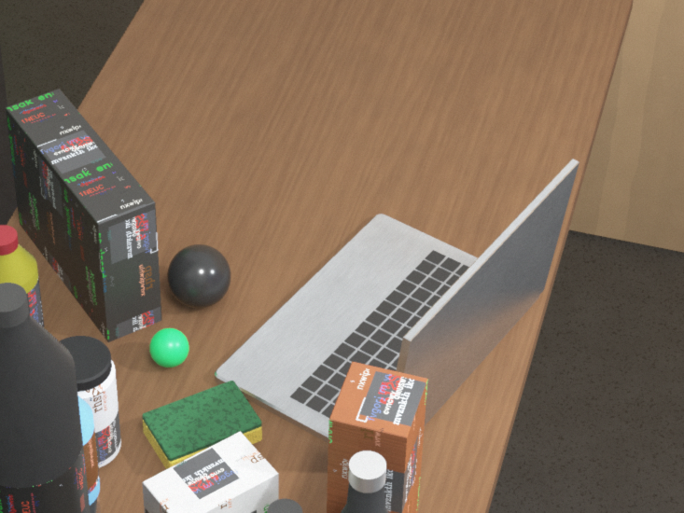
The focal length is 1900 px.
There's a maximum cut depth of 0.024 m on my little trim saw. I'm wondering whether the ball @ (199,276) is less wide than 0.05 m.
no
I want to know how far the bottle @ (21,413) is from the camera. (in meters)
1.37 m
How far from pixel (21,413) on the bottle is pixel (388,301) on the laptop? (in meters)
0.68 m
